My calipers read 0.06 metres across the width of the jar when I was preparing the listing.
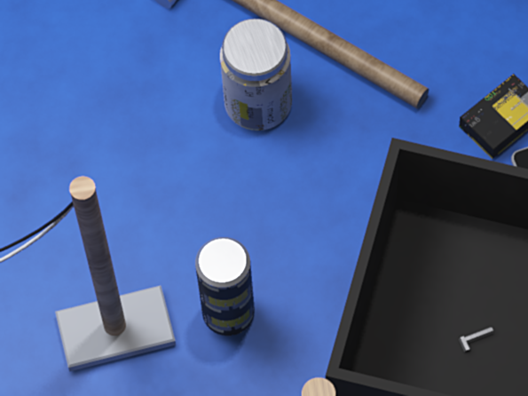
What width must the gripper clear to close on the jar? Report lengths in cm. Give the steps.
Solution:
Physical span = 6.0 cm (as stated)
There's nothing to calculate: the width is 6.0 cm.
